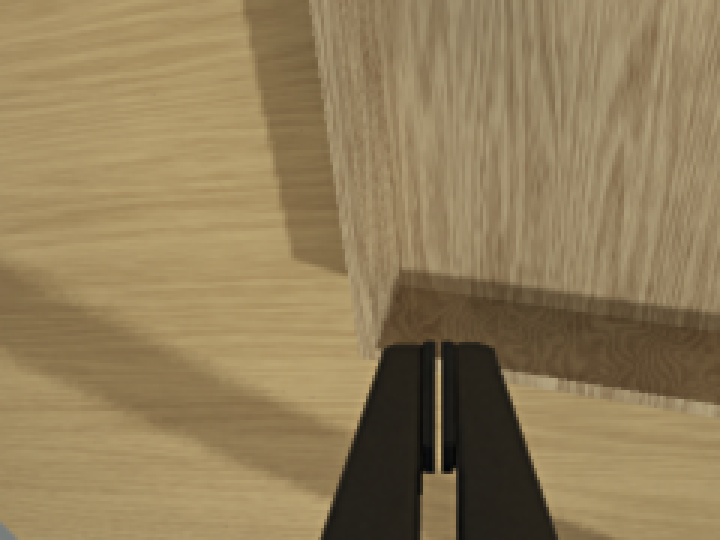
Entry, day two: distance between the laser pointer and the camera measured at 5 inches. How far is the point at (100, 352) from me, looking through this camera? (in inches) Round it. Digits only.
18
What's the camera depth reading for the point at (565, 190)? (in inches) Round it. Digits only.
11
